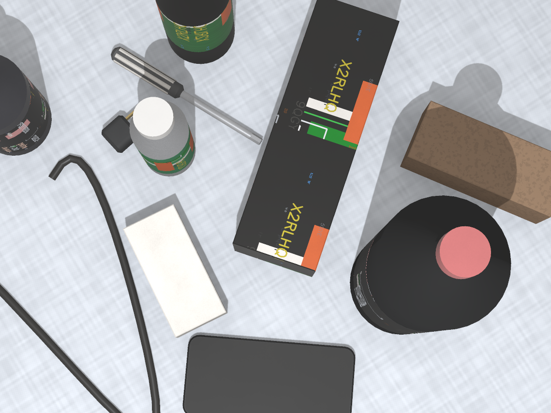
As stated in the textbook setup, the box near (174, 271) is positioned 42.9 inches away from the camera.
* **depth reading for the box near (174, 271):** 42.9 inches
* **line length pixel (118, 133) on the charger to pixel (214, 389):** 10.7 inches
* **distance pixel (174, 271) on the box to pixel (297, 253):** 5 inches
